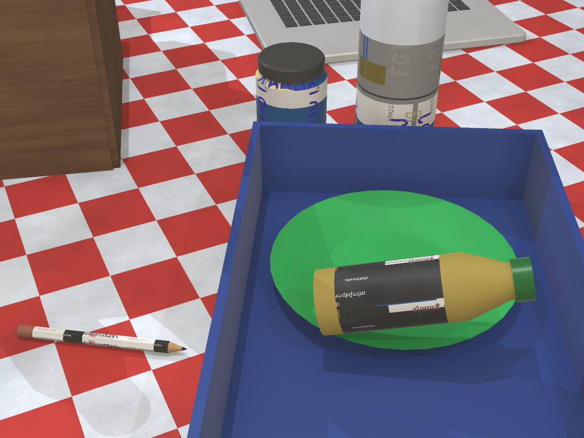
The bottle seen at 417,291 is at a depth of 53.4 cm.
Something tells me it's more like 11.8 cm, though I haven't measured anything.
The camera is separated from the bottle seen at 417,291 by 53.4 cm.
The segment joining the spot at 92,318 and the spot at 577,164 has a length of 49.8 cm.
